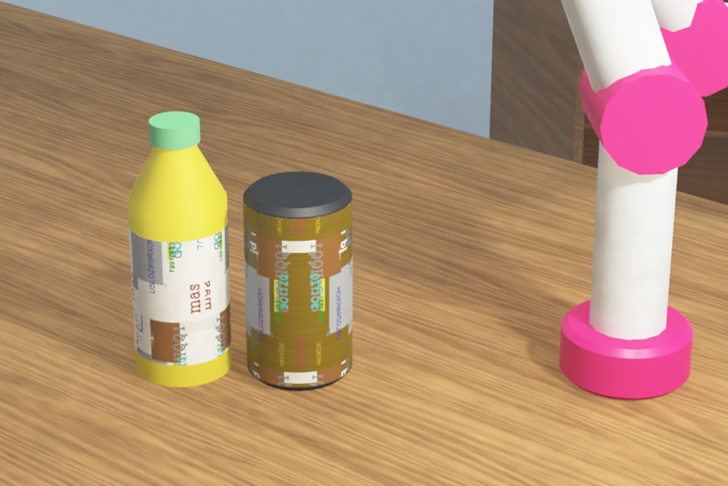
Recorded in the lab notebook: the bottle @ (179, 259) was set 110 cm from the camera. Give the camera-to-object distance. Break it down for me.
Depth ~ 110.0 cm (as stated)
No estimate is needed, so the answer is 110.0 cm.
